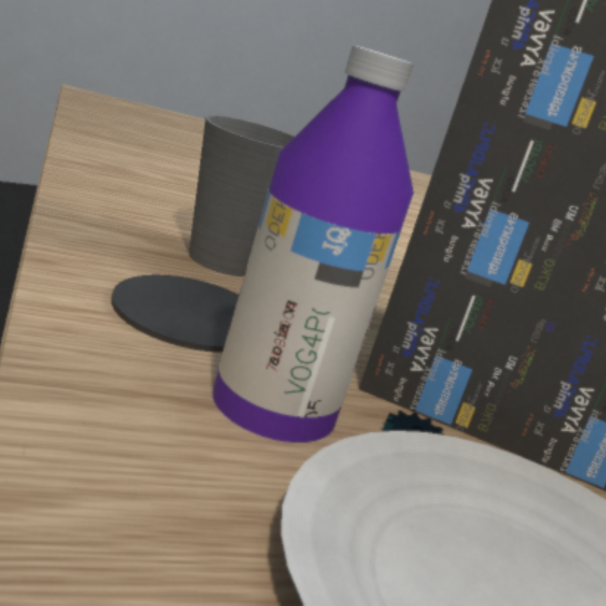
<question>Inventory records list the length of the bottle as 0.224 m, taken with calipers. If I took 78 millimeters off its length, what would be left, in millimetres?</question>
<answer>146</answer>
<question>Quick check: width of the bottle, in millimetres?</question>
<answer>77</answer>
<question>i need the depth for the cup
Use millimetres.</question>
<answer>640</answer>
